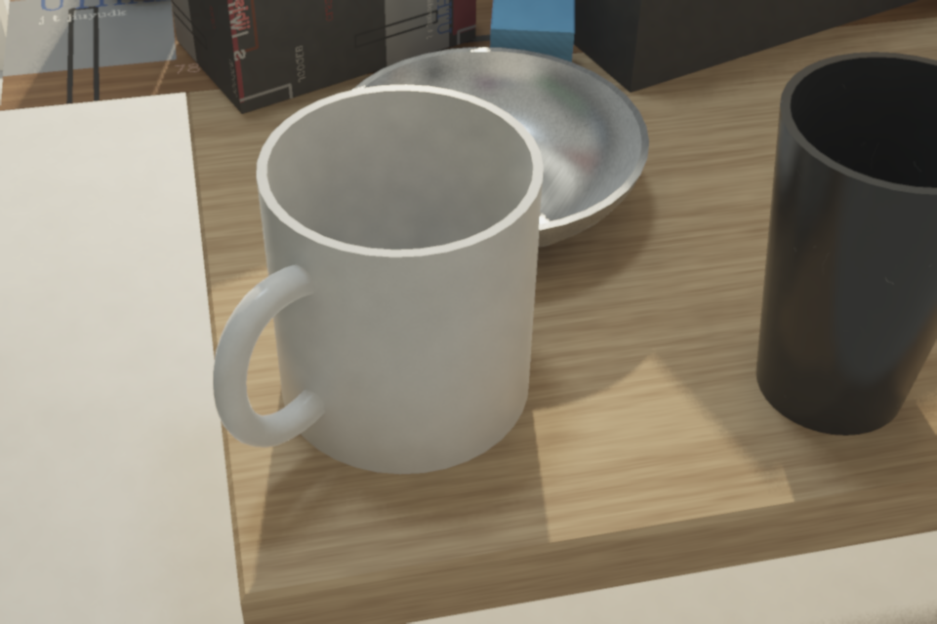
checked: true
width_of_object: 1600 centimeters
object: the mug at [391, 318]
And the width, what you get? Roughly 8.6 centimeters. The 1600 centimeters figure must have the wrong number or unit.
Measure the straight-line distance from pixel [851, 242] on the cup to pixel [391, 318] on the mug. approx 13.7 centimeters
